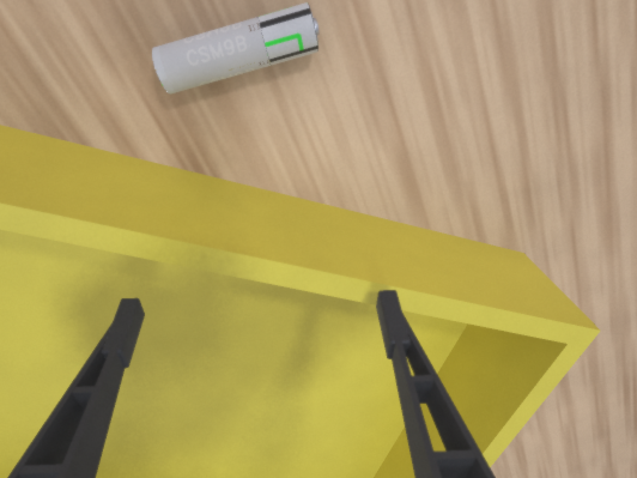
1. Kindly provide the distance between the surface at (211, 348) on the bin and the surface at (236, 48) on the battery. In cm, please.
roughly 13.2 cm
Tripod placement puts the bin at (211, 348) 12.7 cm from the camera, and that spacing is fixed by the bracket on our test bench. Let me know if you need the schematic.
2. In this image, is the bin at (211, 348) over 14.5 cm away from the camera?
no
